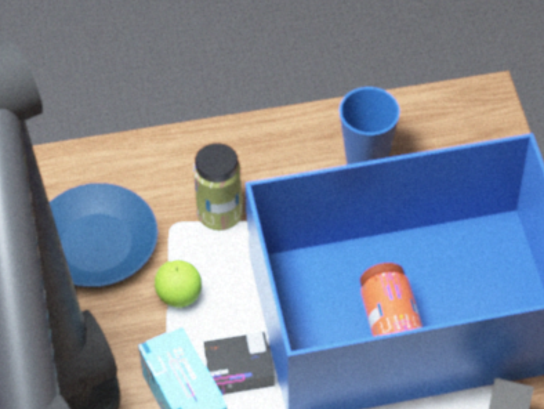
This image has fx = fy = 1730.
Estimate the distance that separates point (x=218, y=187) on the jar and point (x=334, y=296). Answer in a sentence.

In the real scene, point (x=218, y=187) on the jar and point (x=334, y=296) are separated by 0.21 m, point to point.

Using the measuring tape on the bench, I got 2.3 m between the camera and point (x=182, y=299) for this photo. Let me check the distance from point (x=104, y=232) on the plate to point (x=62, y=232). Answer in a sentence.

Measured in 3D, the distance from point (x=104, y=232) on the plate to point (x=62, y=232) is 0.06 m.

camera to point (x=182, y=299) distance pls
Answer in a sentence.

Seen from the camera, point (x=182, y=299) lies at a depth of 2.3 m.

